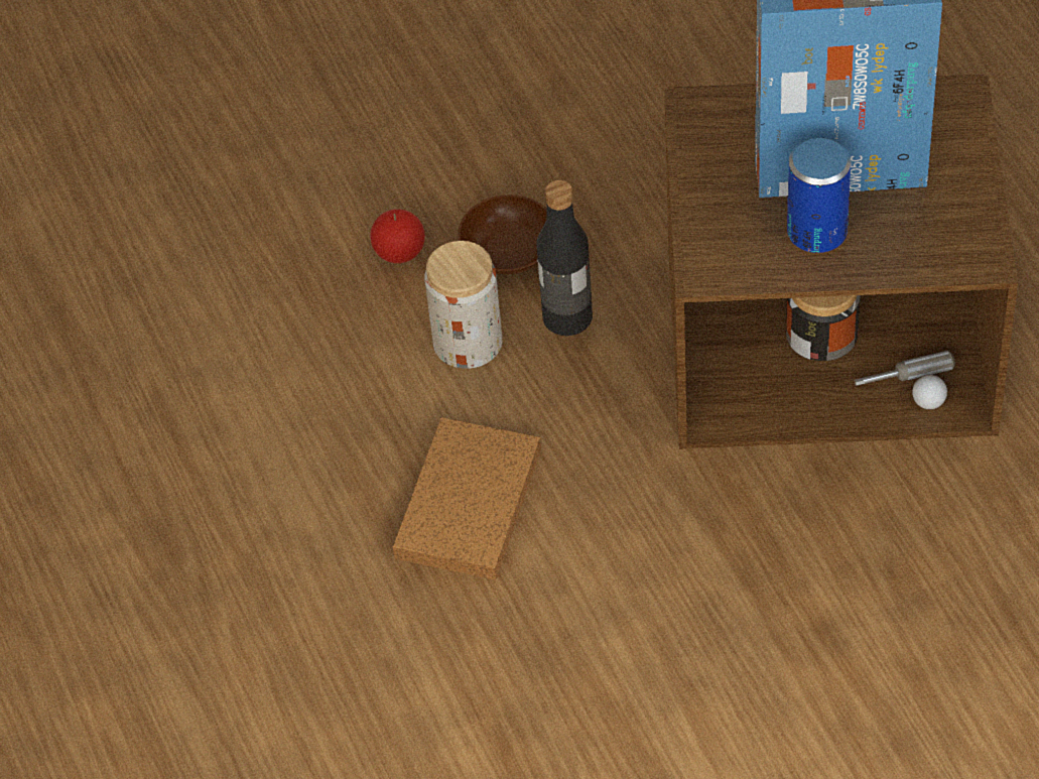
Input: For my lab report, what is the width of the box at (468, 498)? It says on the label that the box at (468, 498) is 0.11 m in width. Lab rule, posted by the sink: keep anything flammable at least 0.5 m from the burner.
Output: 0.11 m.
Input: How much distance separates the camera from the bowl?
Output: 3.19 m.
